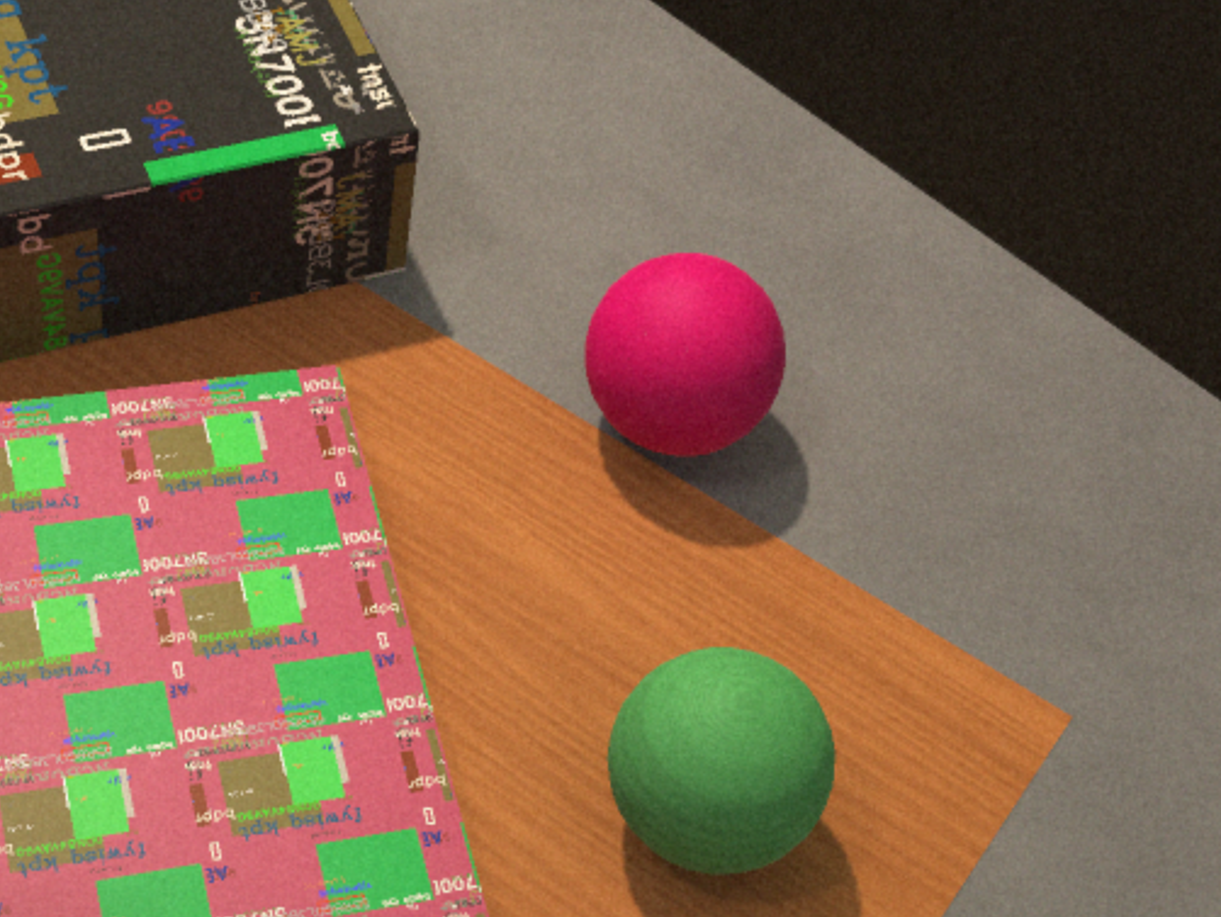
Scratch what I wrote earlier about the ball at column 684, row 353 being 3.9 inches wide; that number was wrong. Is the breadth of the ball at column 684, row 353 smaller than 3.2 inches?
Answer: Yes
